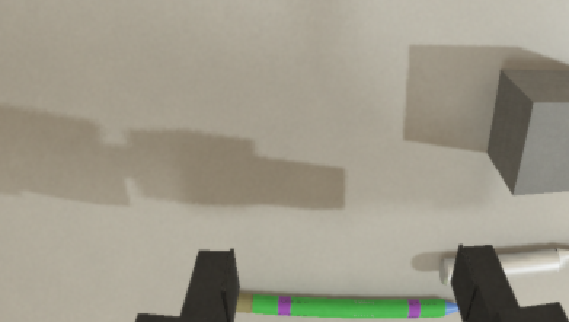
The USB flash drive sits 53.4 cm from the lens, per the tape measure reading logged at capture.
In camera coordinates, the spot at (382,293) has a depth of 21.5 cm.
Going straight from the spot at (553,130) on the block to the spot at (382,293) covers 11.9 cm.
